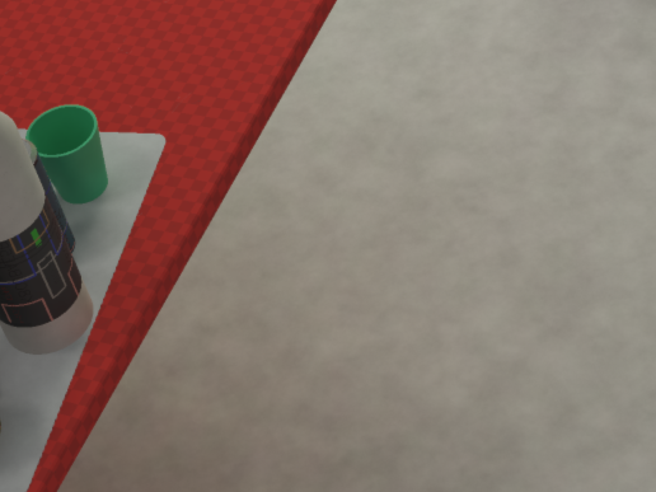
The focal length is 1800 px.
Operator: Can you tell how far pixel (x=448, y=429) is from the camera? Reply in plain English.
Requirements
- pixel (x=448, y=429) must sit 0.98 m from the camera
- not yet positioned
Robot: The distance from the camera to pixel (x=448, y=429) is 2.41 m.
